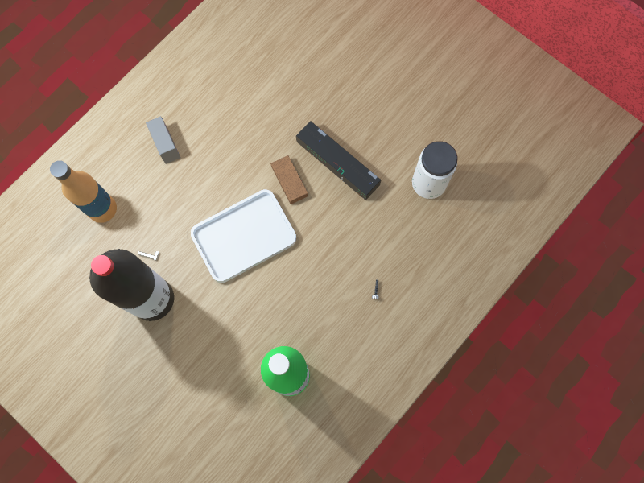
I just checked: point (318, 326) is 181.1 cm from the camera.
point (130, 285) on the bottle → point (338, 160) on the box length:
67.8 cm
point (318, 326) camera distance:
181.1 cm
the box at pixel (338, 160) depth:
187.7 cm
